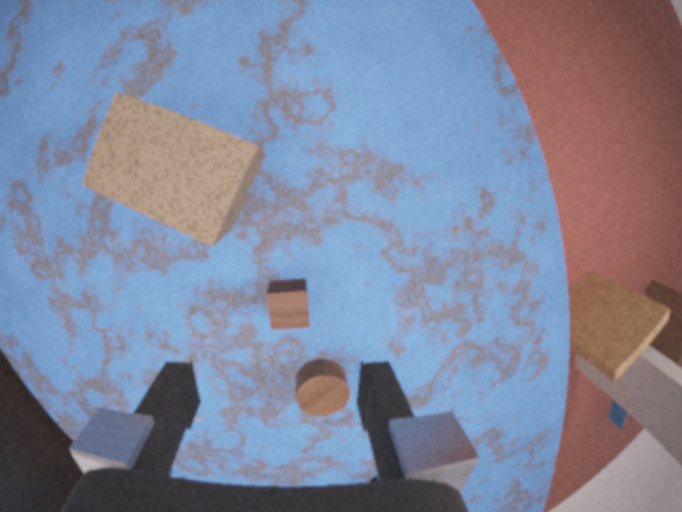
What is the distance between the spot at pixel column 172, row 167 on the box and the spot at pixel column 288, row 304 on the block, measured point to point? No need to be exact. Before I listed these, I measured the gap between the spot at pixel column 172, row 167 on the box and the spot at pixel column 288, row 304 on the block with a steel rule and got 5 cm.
5 cm
